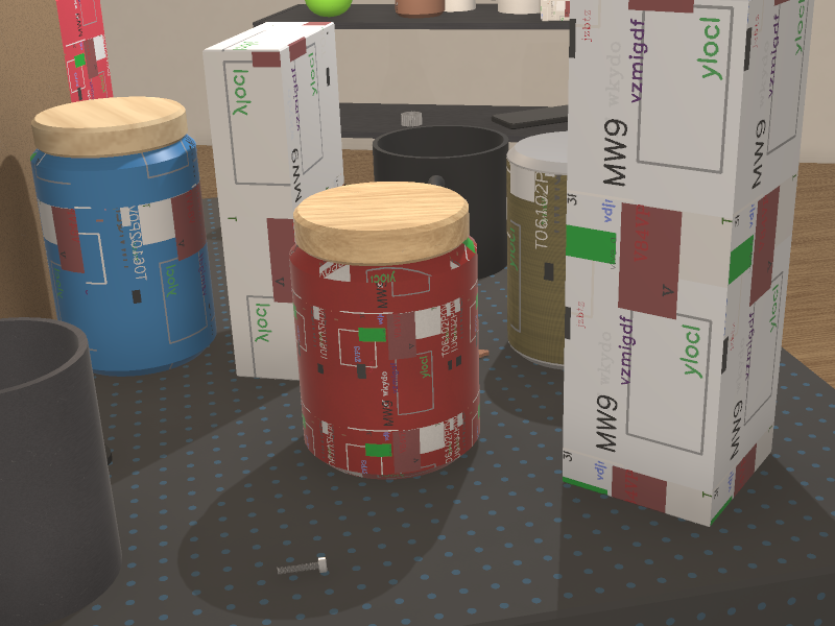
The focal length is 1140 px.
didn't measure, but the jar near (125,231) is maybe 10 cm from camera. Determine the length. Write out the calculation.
Distance from the camera ≈ 59.5 cm
Opposite edges: (107, 99), (138, 374)
Apparent size = sqrt((138 - 107)^2 + (374 - 99)^2) = 277 px
Actual size = distance from the camera * apparent size / focal length = 59.5 * 277 / 1140 = 14.5 cm
